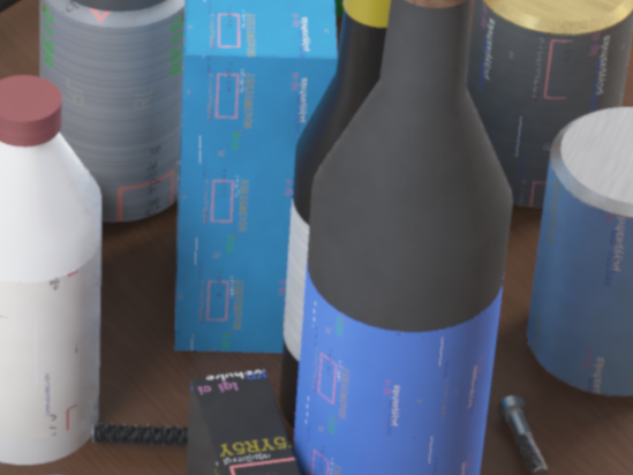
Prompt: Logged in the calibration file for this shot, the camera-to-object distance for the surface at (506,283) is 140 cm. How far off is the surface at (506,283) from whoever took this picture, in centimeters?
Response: 140 cm

